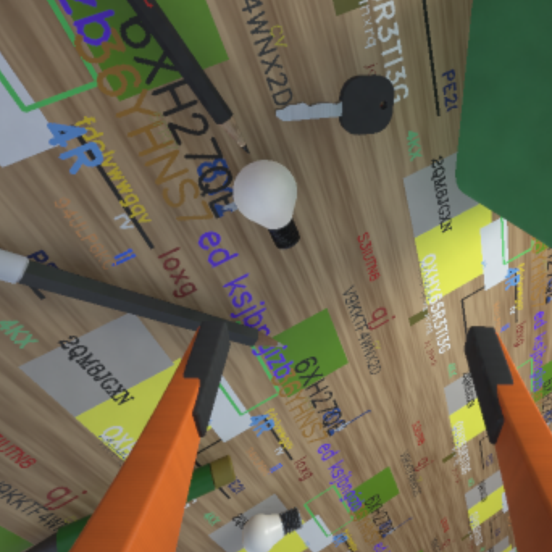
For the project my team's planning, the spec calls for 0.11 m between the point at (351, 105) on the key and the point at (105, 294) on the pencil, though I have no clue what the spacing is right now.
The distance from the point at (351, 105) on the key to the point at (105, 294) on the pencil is 0.13 m.
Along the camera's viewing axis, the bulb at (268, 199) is 0.16 m out.
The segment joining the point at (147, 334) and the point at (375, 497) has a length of 0.27 m.
